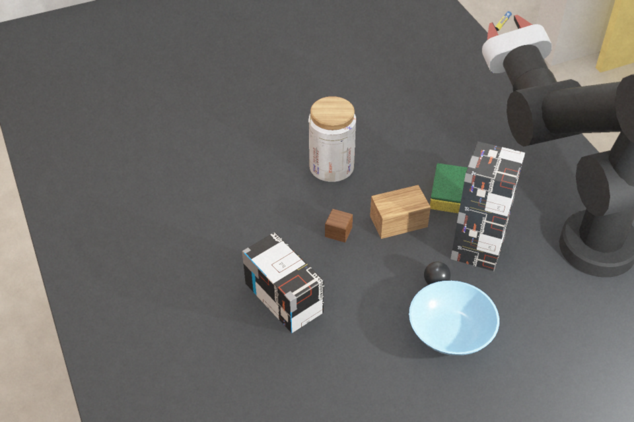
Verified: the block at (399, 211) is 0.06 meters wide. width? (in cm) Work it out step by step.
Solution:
Actual size = 6.0 cm (given)
No estimate is needed, so the answer is 6.0 cm.
